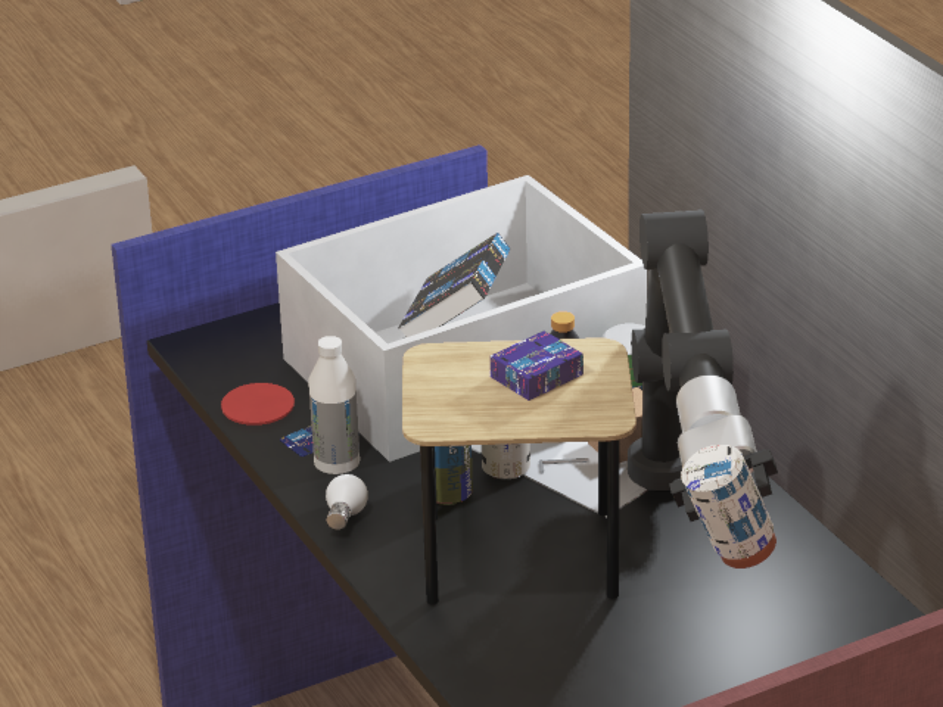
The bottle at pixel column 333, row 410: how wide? Maybe 0.06 m.
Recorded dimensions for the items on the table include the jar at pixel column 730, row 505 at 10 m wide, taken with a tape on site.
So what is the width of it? Roughly 0.07 m. The 10 m figure must have the wrong number or unit.
